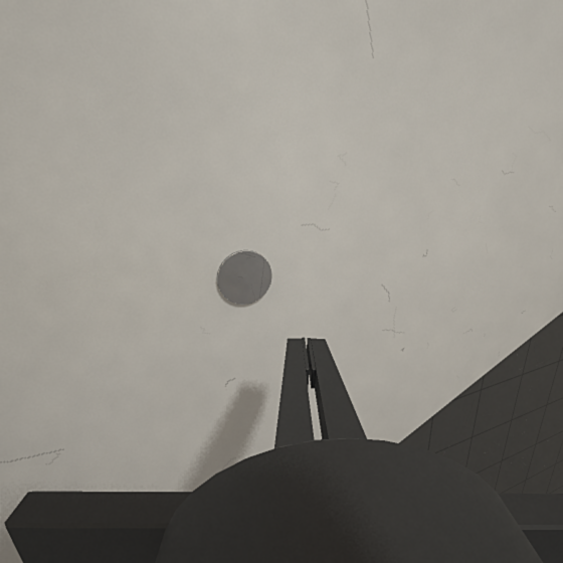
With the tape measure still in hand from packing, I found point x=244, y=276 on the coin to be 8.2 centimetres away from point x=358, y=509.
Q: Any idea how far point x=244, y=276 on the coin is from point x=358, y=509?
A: 8.2 centimetres.
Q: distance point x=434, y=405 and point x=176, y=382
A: Around 13.4 centimetres.
